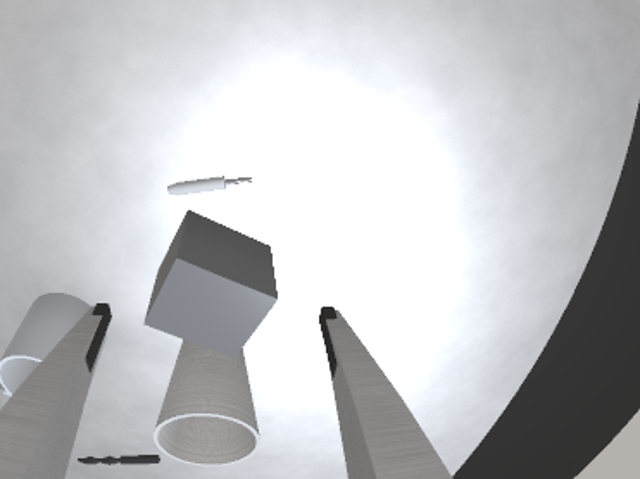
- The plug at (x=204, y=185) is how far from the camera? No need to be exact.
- Close to 25 centimetres.
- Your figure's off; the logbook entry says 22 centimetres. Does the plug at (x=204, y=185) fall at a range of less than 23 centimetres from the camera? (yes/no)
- Yes.
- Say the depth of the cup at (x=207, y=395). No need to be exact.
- That's 22 centimetres.
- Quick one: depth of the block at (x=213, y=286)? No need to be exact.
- That's 20 centimetres.
